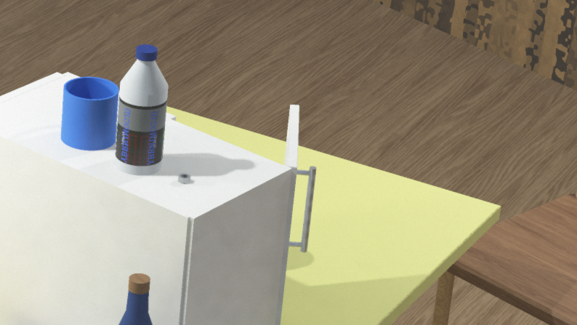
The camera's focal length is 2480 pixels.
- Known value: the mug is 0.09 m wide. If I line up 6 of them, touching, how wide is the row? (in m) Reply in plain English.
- That would be 0.54 m.
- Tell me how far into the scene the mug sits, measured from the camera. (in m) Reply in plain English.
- 4.08 m from the camera.
